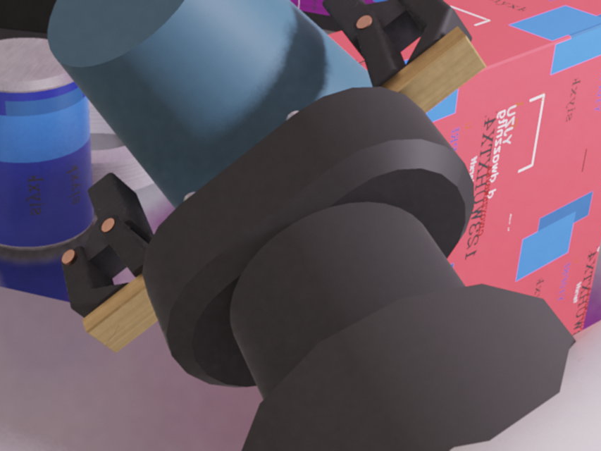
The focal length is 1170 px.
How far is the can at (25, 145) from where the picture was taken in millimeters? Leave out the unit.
666
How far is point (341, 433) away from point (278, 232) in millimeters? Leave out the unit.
72
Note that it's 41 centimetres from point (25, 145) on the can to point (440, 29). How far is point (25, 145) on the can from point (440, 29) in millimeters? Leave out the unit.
410
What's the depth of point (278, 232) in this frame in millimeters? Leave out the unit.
280
